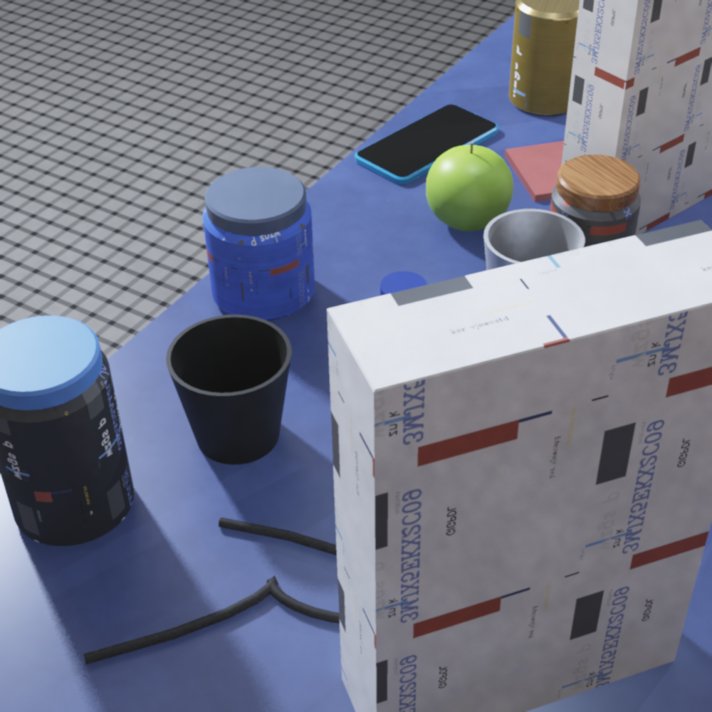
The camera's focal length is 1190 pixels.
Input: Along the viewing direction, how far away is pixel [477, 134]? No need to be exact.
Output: around 116 cm
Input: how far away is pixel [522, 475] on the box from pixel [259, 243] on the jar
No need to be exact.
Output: around 41 cm
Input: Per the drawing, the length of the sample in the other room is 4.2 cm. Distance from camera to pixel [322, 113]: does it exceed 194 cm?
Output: yes
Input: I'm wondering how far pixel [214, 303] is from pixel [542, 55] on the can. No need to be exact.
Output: around 43 cm
